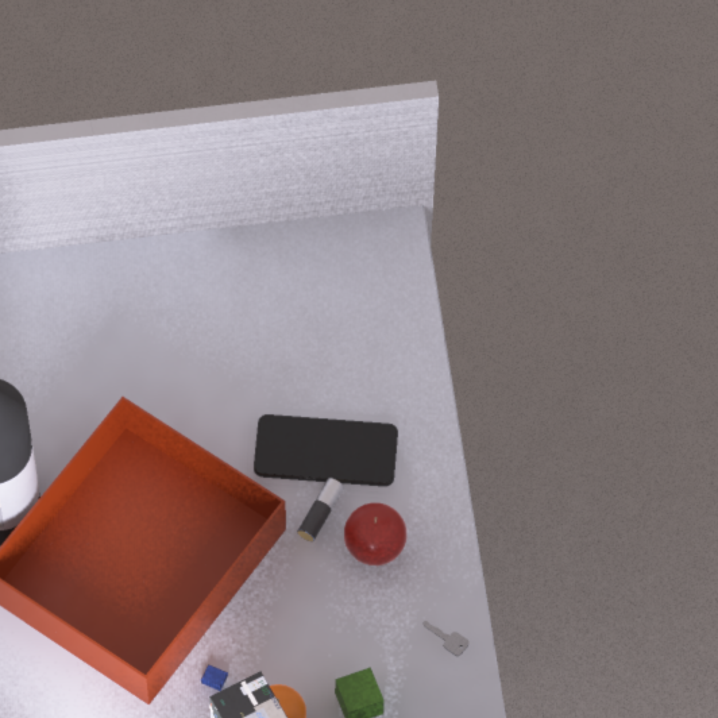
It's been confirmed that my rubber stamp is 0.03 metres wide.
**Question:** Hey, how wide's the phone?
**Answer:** 0.07 metres.

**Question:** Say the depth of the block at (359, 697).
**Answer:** 4.21 metres.

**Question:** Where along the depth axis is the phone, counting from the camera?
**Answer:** 4.37 metres.

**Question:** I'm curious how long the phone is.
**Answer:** 0.15 metres.

